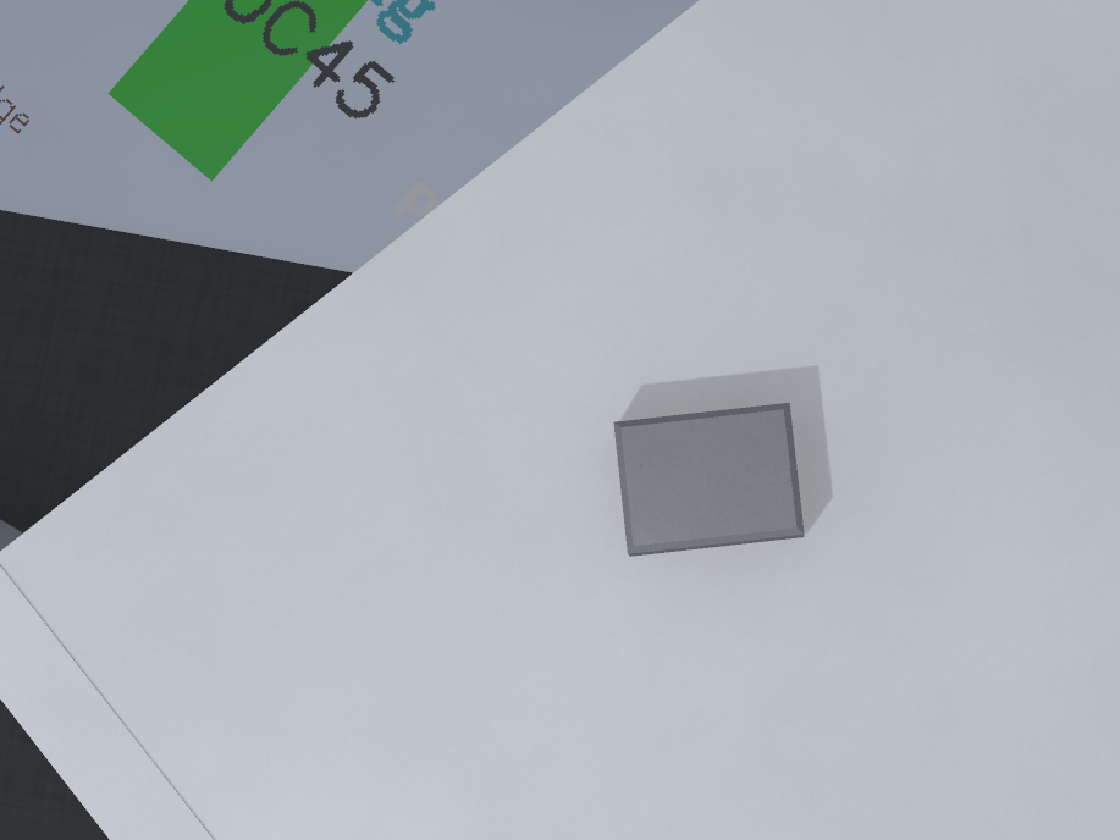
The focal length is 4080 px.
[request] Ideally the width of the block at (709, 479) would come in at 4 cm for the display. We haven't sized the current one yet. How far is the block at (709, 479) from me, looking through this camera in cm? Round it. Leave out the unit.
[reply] 77
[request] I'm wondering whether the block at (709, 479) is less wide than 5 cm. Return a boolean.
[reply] true
